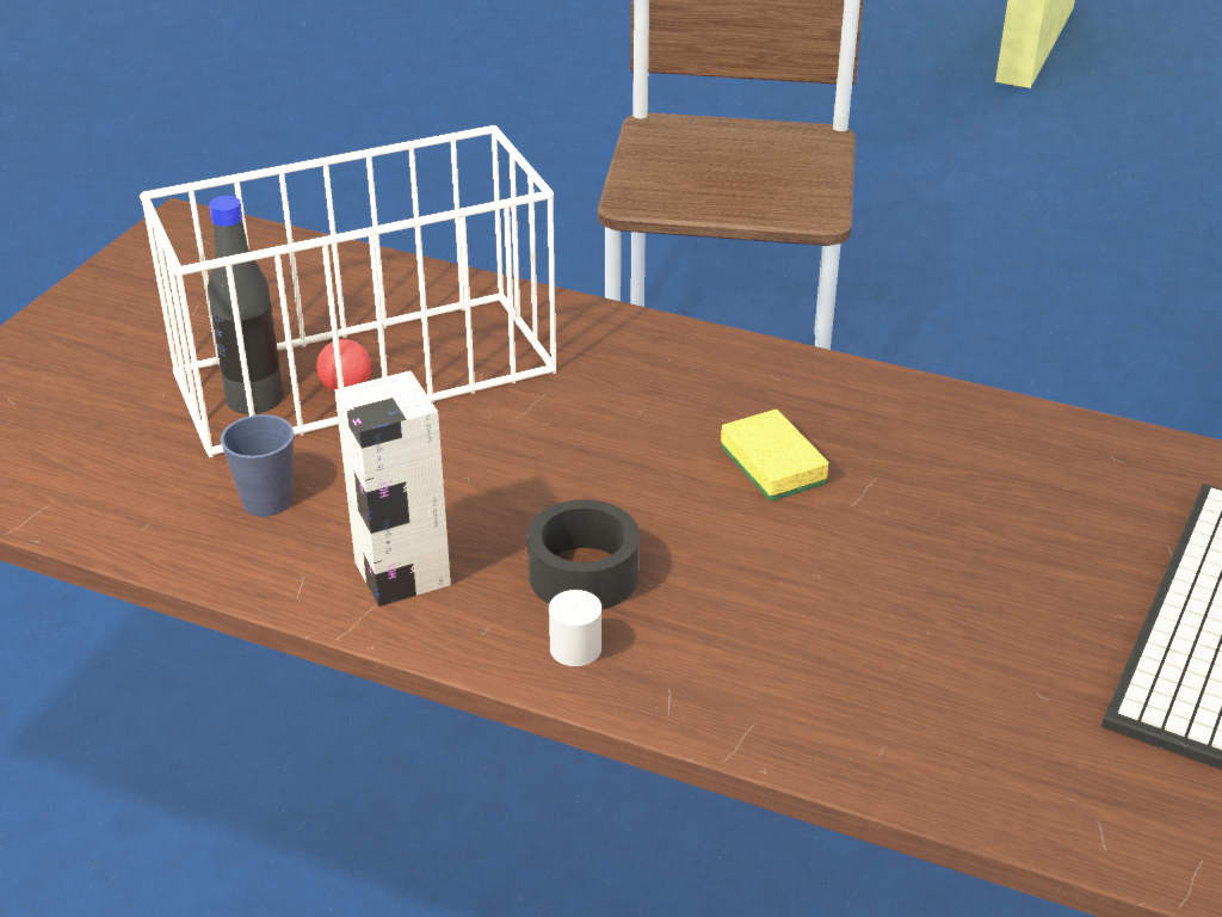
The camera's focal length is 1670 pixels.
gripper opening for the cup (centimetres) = 6
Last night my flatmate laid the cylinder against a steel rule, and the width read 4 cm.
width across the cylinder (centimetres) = 4
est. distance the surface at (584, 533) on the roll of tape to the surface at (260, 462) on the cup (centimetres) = 29
